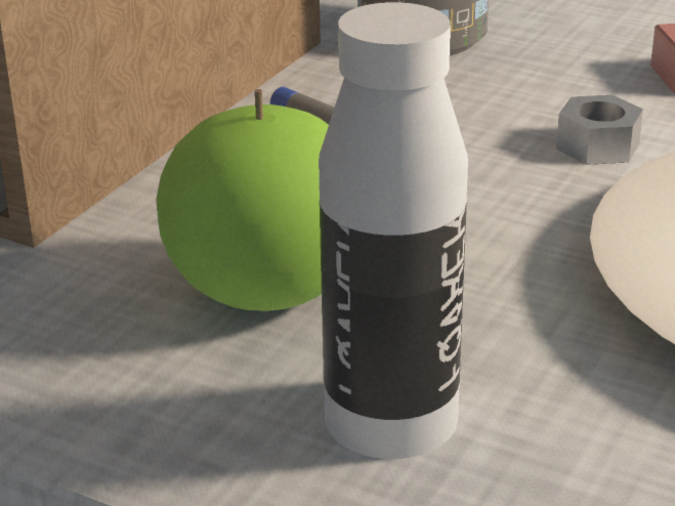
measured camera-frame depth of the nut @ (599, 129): 581 mm
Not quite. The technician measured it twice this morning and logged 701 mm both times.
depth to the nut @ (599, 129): 701 mm
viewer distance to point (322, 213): 480 mm
